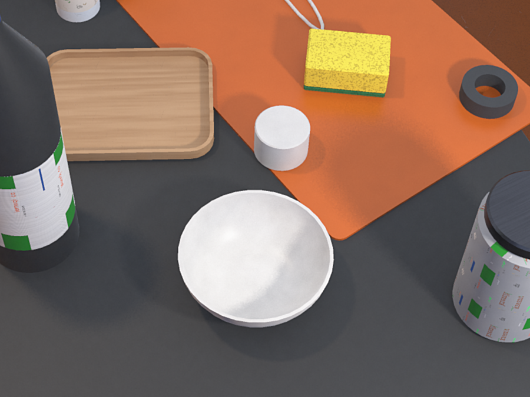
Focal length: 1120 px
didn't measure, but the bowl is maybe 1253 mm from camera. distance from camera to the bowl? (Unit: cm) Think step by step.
Real size ~ 14.0 cm
Edges: (178, 258), (333, 258)
Size in the image = 333 - 178 = 155 px
Depth = focal length * real size / size in the image = 1120 * 14.0 / 155 = 101.2 cm
